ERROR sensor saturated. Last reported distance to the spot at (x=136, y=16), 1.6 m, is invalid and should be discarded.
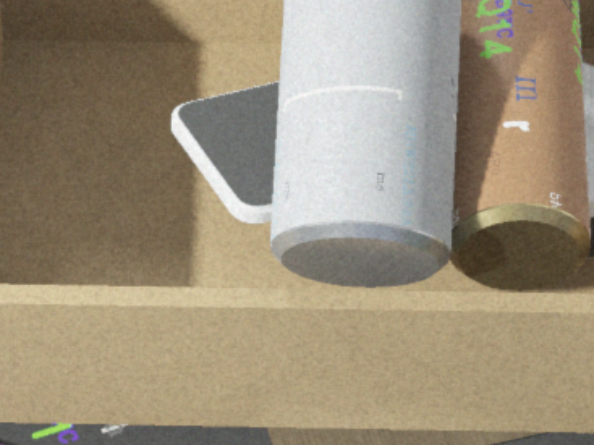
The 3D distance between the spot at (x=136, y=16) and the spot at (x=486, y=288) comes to 0.19 m.
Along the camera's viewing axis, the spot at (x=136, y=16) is 1.48 m out.
